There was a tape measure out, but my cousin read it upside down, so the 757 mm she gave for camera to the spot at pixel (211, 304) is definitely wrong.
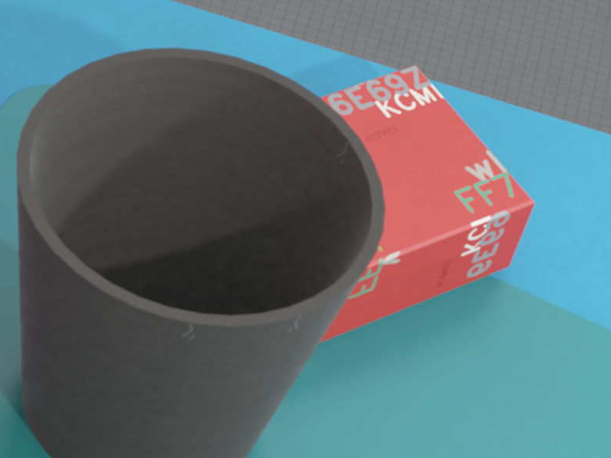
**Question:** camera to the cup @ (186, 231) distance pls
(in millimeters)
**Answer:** Maybe 676 millimetres.

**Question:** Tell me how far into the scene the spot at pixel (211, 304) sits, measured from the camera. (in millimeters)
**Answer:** Close to 686 millimetres.

